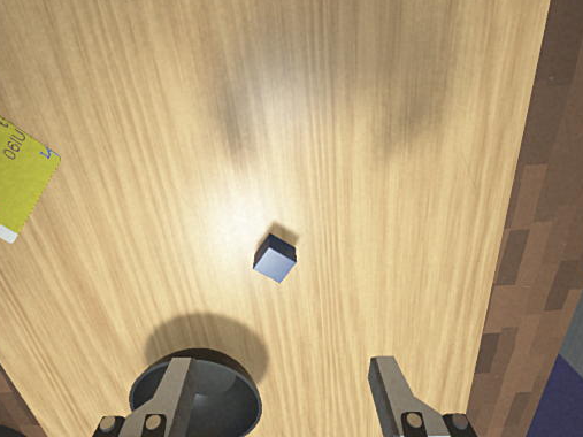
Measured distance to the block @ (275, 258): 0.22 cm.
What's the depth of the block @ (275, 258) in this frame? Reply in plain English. That 0.22 cm doesn't fit this picture. I'd estimate 0.224 m.
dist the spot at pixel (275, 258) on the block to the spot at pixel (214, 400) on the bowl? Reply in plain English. Straight line: 0.177 m.
